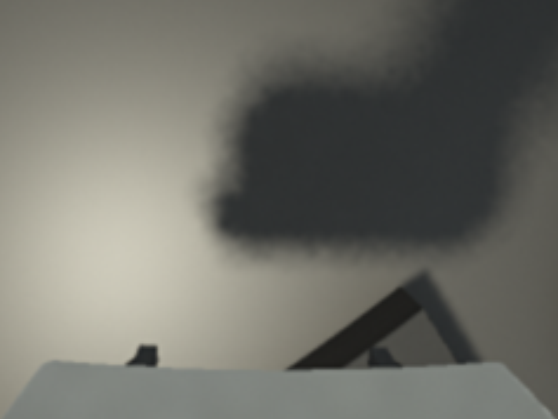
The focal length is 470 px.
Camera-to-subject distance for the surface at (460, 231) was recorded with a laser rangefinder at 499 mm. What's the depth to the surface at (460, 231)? The distance from the camera to the surface at (460, 231) is 499 mm.
